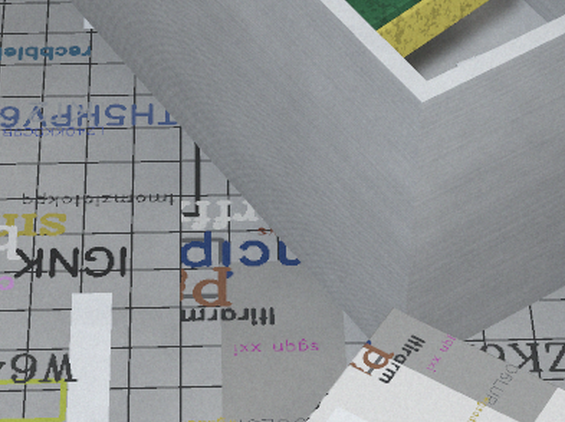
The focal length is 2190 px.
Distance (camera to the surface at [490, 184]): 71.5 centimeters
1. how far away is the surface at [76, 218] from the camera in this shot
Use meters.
0.81 meters
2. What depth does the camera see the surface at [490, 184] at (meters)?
0.715 meters
